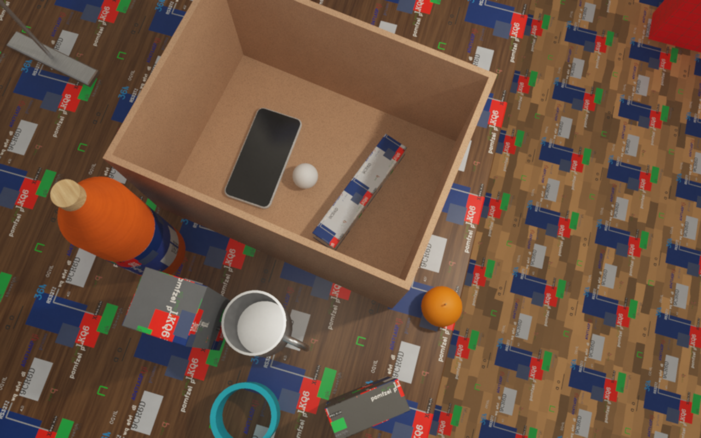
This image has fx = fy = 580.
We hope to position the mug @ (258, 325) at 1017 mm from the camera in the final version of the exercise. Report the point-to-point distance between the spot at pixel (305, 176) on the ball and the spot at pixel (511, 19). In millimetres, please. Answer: about 463 mm
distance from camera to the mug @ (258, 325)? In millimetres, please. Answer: about 872 mm
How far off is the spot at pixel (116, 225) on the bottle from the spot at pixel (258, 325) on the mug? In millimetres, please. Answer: about 291 mm
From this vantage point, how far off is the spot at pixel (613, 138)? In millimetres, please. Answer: about 1741 mm
